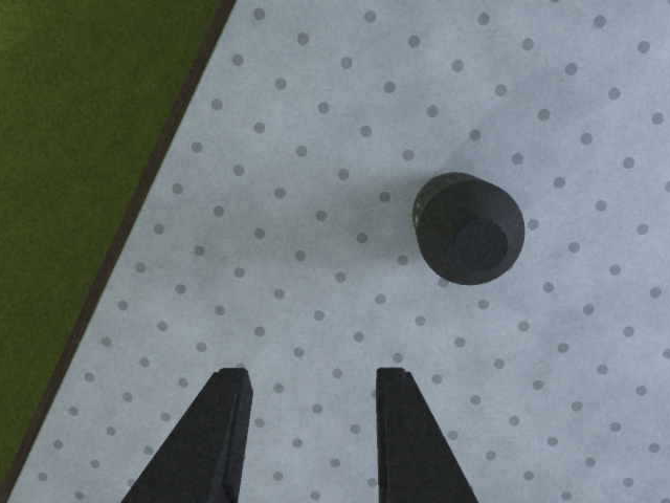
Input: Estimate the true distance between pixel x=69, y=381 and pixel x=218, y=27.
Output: 83.8 centimetres
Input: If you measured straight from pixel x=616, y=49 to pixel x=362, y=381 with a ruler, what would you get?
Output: 33.8 centimetres
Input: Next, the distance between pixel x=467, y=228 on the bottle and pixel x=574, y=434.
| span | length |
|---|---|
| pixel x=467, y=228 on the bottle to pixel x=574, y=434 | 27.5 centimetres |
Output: 27.5 centimetres
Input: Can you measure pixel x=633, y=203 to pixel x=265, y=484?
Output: 40.6 centimetres
